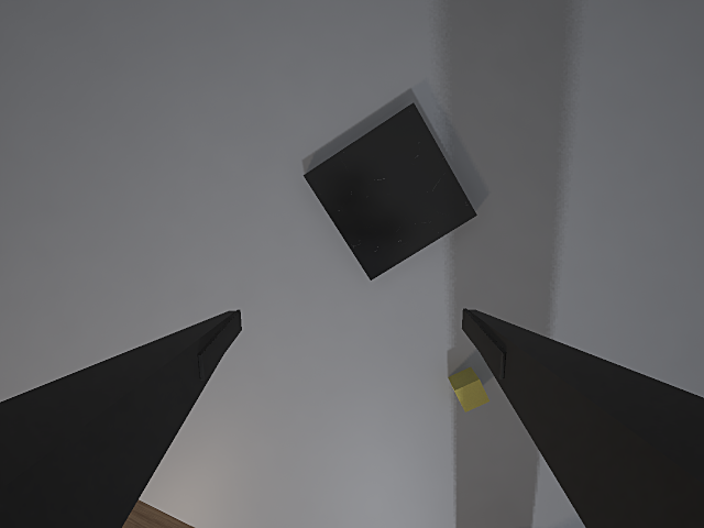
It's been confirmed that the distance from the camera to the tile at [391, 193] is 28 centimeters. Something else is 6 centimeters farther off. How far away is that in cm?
34

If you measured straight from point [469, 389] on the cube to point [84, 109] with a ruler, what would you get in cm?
36.2

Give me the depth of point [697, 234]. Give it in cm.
29.7

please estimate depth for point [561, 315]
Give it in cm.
30.9

